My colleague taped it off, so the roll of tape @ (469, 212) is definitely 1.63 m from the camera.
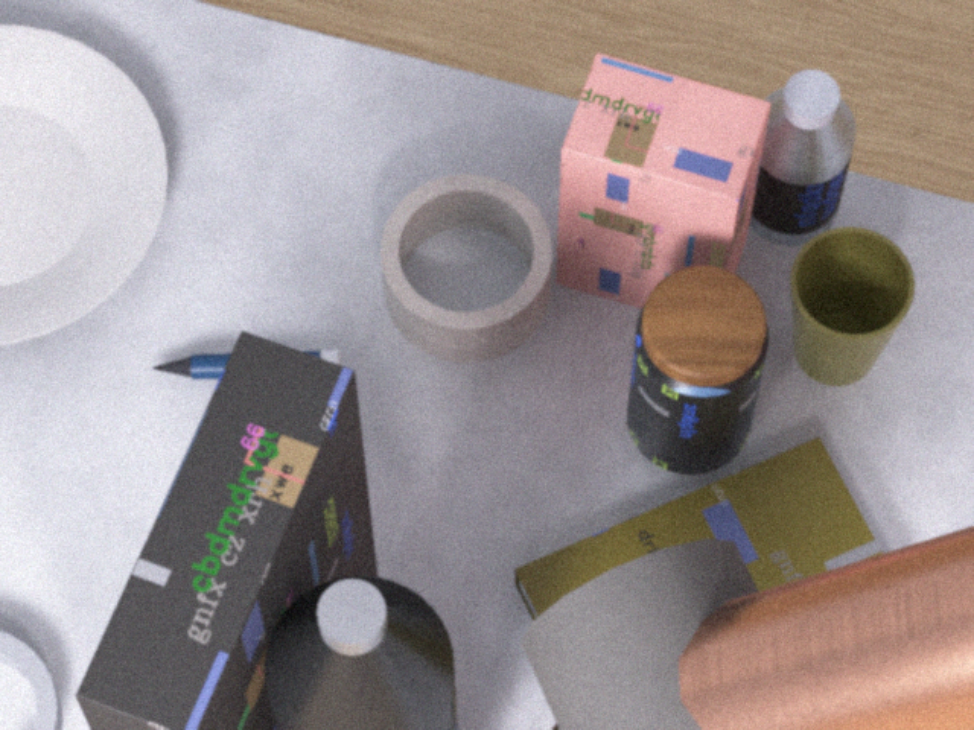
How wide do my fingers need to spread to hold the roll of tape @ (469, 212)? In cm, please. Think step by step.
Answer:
Depth: about 163.0 cm (your figure)
Edge pixels: (382, 269), (550, 269)
Apparent size = 550 - 382 = 168 px
Focal length: about 2920 px
Real size = depth * apparent size / focal length = 163.0 * 168 / 2920 = 9.4 cm
